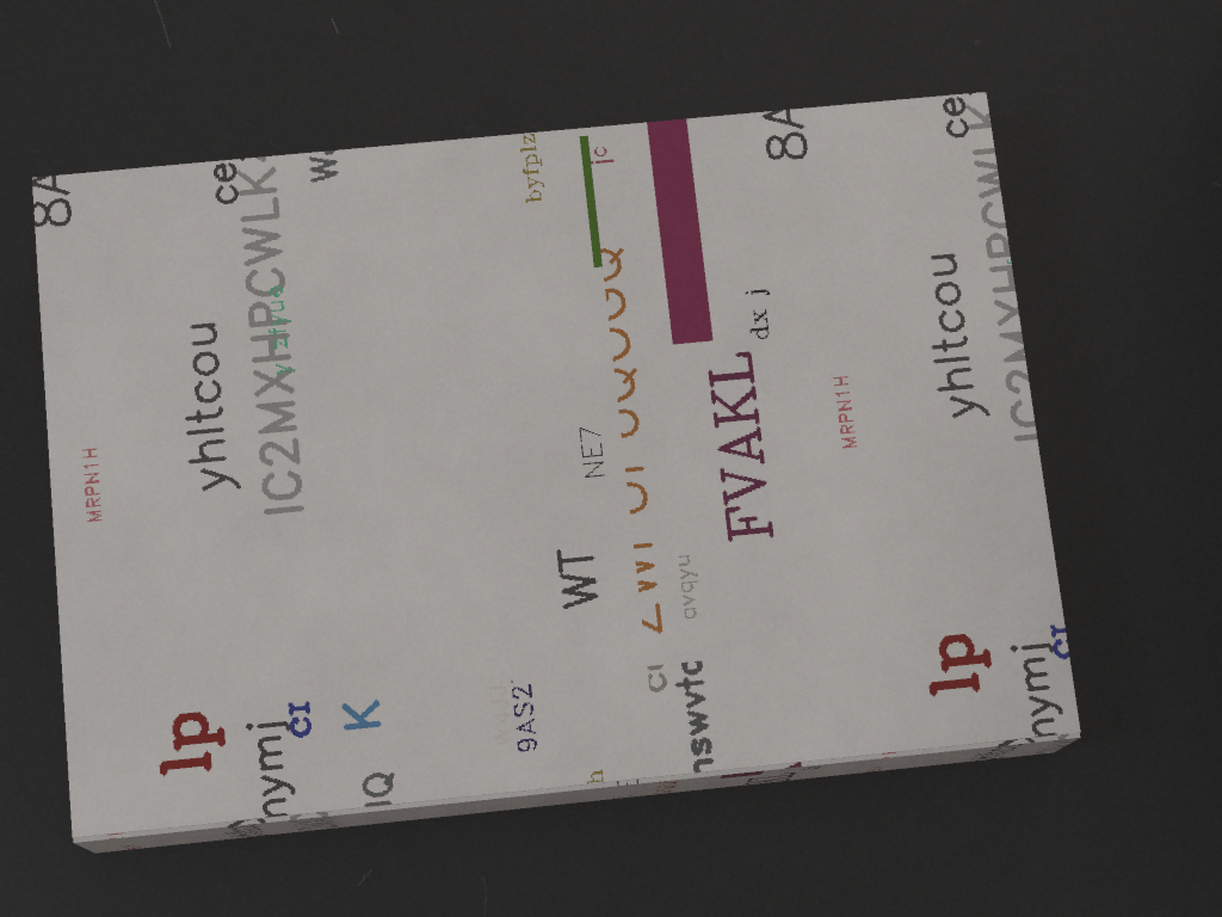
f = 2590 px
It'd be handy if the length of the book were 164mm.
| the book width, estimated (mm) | 146 |
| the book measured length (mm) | 211 |
